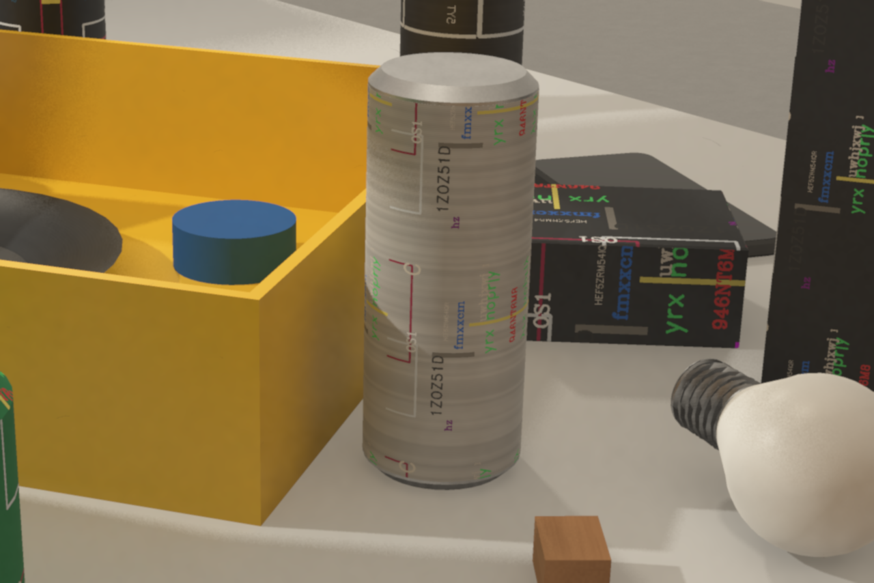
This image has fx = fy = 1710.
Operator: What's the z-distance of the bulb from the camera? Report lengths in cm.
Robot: 49.3 centimeters.
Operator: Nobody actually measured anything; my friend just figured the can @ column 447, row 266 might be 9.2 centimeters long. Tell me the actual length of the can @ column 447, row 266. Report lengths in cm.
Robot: 14 centimeters.
